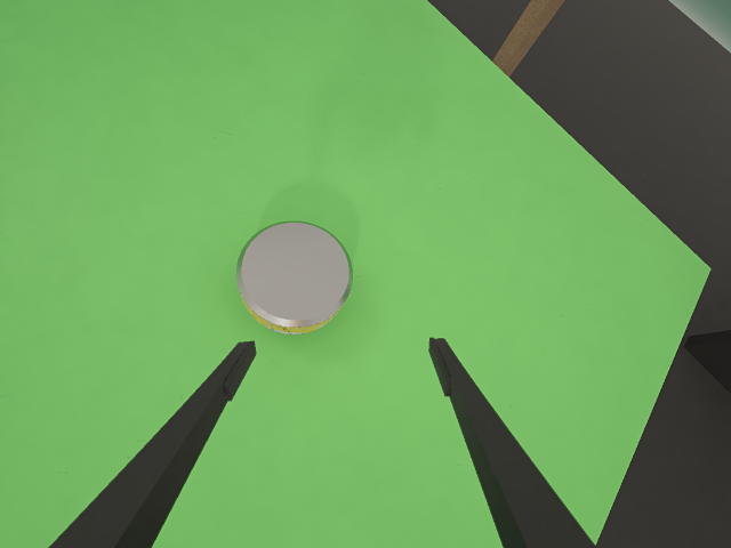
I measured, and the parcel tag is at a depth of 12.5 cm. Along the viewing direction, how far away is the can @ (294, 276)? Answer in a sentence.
Measured from the camera, the can @ (294, 276) is 22.7 cm away.
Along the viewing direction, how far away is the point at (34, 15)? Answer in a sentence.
The scene depth at the point at (34, 15) is 29 cm.
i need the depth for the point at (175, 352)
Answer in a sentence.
The point at (175, 352) has a depth from the camera of 22.2 cm.
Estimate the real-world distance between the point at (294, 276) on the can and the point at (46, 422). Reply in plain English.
Straight-line distance, the point at (294, 276) on the can to the point at (46, 422): 17.2 cm.
